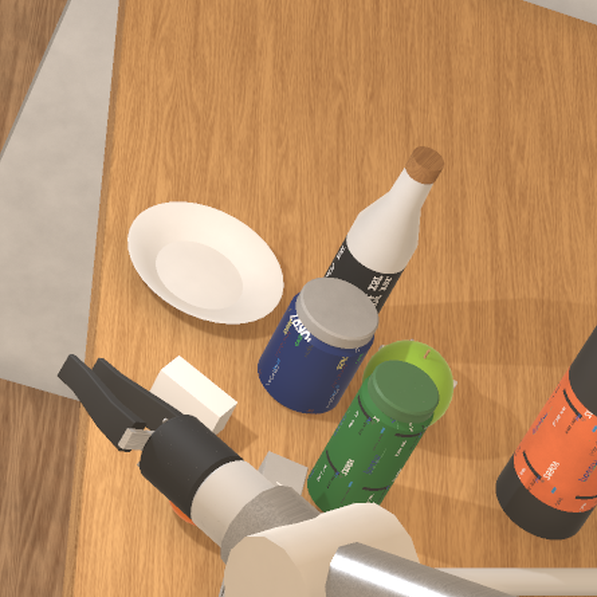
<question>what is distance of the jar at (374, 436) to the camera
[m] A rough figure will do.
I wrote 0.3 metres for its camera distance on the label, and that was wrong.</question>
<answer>2.7 metres.</answer>
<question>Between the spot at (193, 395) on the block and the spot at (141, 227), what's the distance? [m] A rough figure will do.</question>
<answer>0.2 metres.</answer>
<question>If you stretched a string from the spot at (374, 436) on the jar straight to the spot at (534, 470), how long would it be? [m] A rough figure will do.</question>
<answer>0.2 metres.</answer>
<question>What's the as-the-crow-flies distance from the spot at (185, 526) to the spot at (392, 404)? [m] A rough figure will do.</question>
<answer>0.2 metres.</answer>
